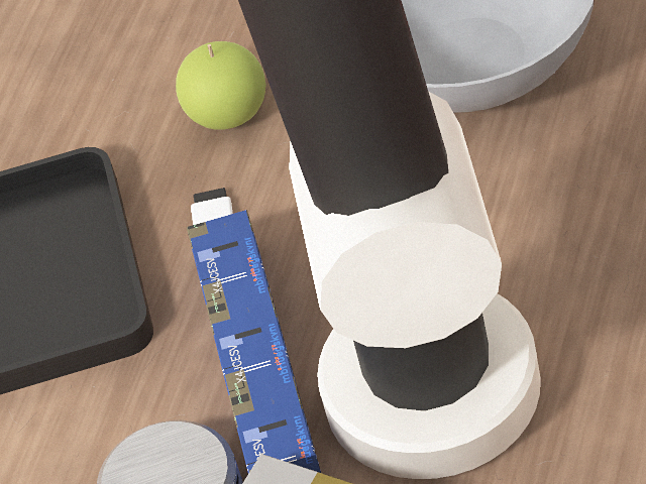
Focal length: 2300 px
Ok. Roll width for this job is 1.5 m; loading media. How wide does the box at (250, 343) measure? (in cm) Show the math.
Depth: about 142.7 cm
Edges: (219, 358), (283, 341)
Size in the image = sqrt((283 - 219)^2 + (358 - 341)^2) = 66 px
Real size = depth * size in the image / focal length = 142.7 * 66 / 2300 = 4.1 cm
